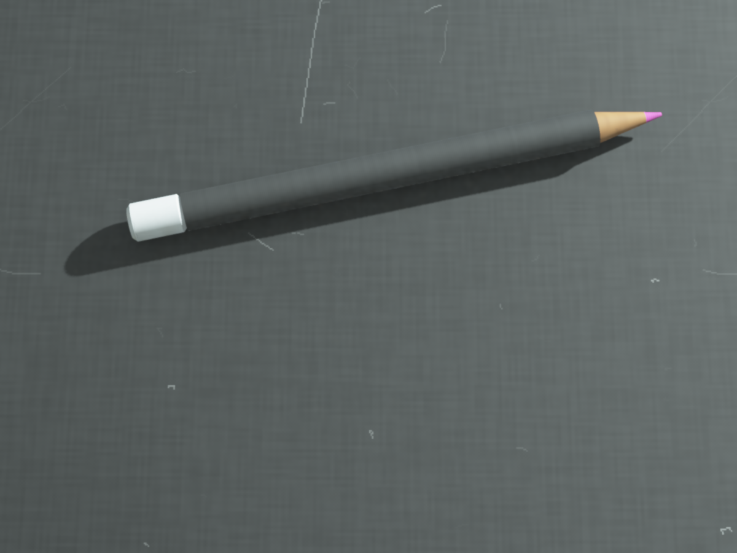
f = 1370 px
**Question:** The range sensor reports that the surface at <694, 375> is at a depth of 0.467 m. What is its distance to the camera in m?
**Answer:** 0.467 m

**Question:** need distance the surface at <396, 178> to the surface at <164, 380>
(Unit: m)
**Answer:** about 0.106 m

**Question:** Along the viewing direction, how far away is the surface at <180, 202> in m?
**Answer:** about 0.472 m

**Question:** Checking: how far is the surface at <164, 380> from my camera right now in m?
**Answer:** about 0.467 m

